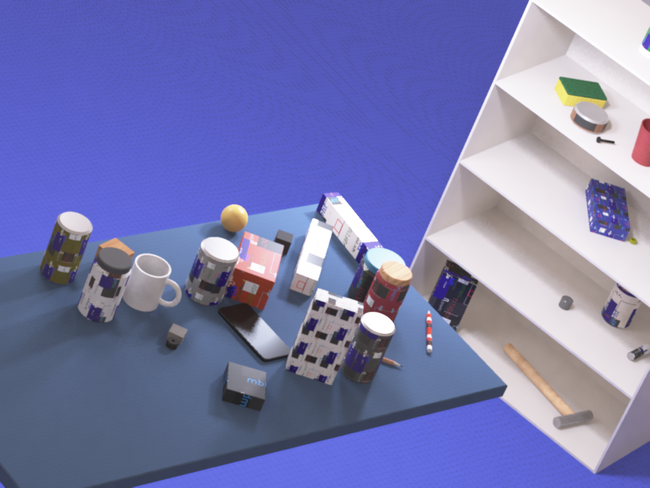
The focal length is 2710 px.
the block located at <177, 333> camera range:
4.87 metres
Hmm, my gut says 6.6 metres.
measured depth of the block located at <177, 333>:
4.87 metres
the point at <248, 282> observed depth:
5.01 metres
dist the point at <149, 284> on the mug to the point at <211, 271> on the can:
0.13 metres
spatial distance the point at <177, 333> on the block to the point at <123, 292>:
0.14 metres
